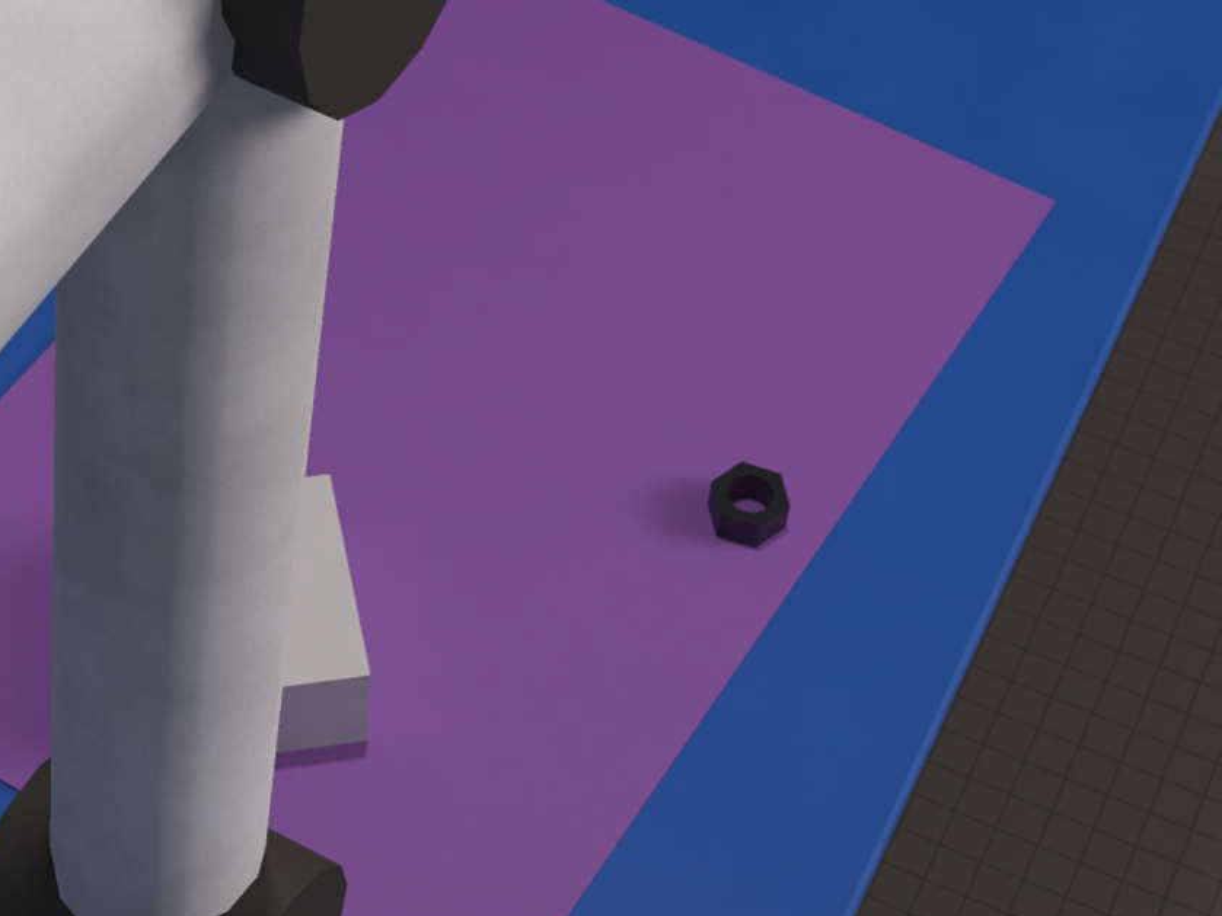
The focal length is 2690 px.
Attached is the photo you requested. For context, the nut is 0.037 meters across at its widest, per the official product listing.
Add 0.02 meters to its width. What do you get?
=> 0.057 meters
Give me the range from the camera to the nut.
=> approximately 1.245 meters
